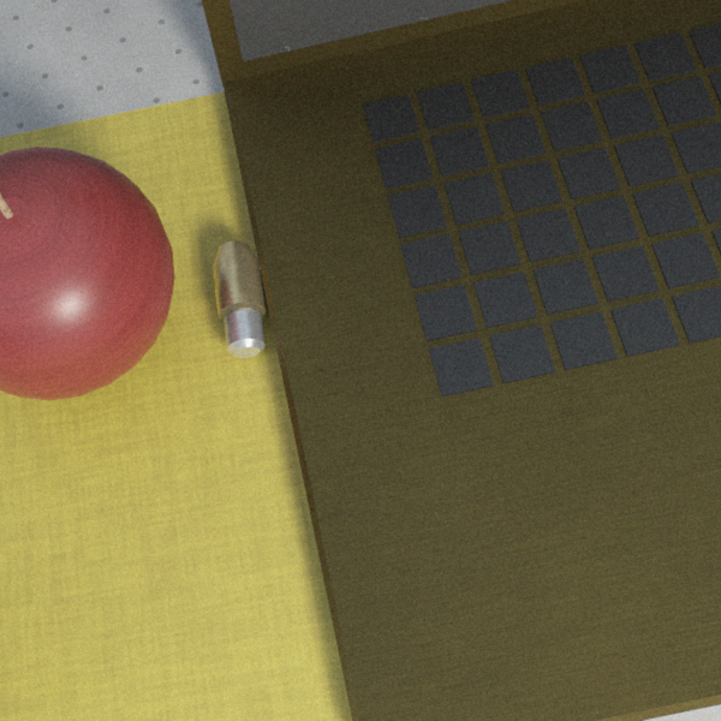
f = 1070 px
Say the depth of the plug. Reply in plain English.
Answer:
It's 34.1 cm away.
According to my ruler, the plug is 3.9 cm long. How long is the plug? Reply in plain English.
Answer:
Based on your figure, 3.9 cm.
